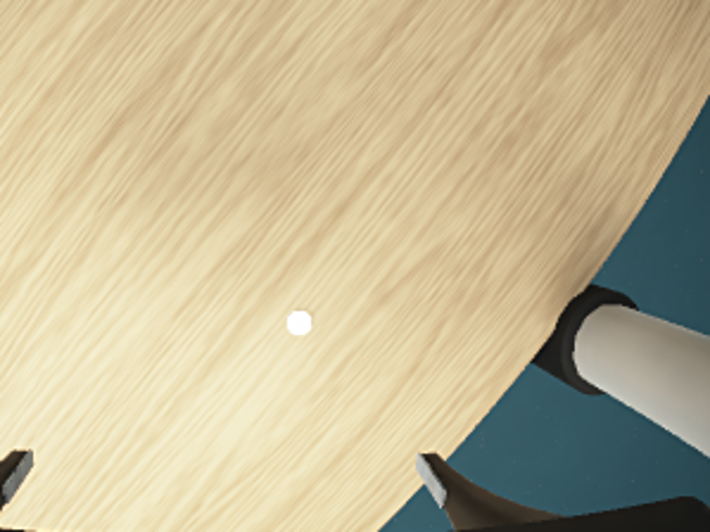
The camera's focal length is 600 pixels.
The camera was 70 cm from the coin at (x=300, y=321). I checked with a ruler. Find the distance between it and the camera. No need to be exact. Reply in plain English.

70 cm, as you mentioned.

